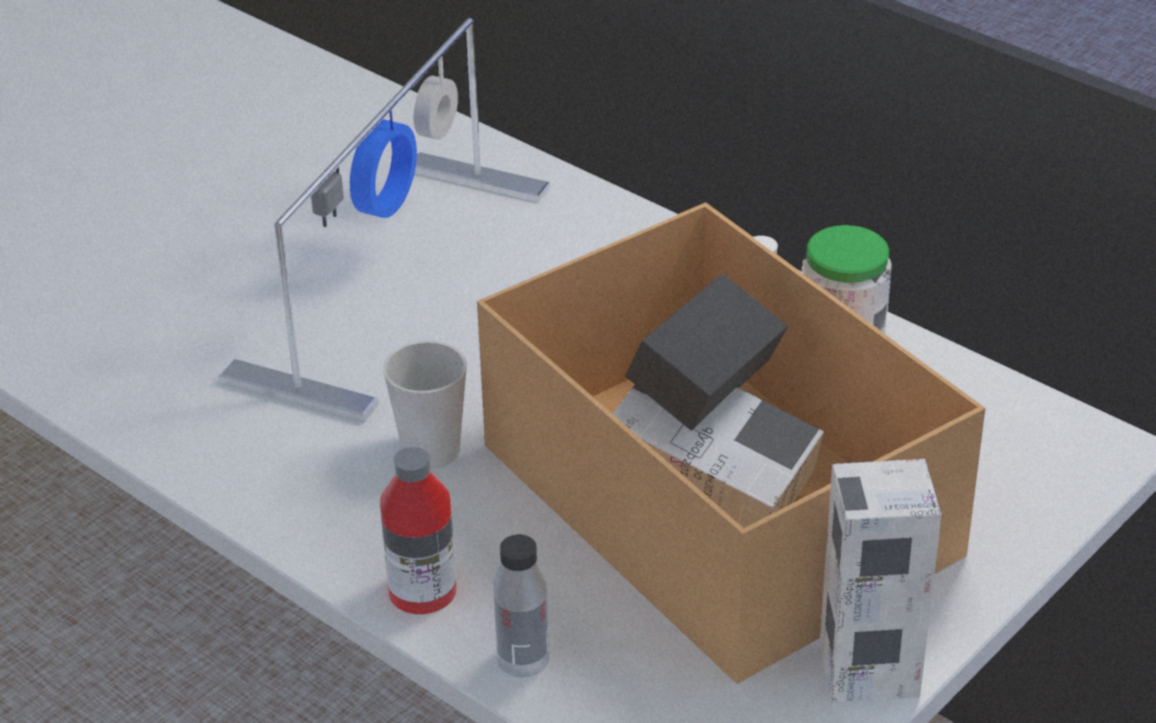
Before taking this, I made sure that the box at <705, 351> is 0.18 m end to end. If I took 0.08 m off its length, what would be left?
0.1 m
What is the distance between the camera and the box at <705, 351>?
2.58 m
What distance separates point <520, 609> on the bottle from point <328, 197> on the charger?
0.67 m
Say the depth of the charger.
2.79 m
